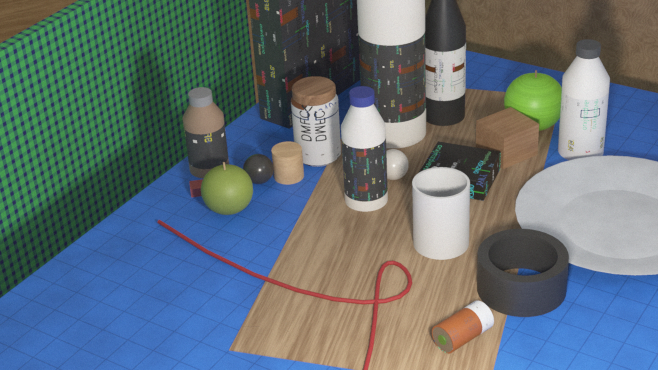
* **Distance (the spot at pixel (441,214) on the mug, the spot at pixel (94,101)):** 66 cm
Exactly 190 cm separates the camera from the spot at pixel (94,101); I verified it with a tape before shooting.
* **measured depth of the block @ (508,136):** 162 cm
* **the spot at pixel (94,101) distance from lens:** 190 cm
